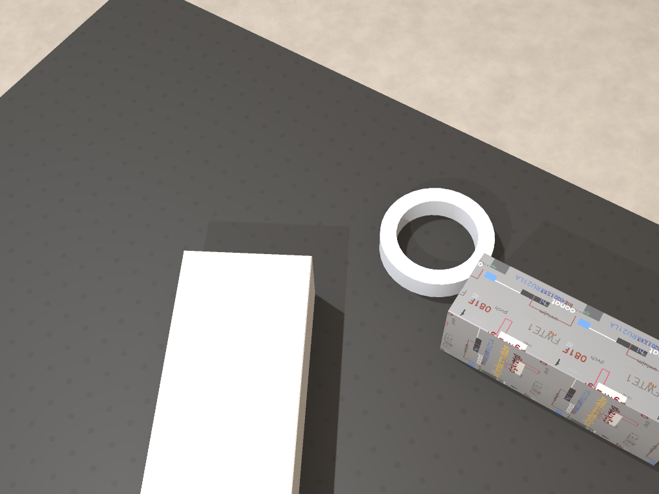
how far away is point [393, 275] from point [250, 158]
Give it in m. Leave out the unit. 0.202
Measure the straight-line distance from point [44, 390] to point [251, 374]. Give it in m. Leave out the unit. 0.203
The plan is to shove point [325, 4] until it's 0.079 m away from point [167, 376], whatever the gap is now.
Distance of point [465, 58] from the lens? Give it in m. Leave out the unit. 2.024
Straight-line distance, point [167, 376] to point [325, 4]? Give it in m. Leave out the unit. 1.639
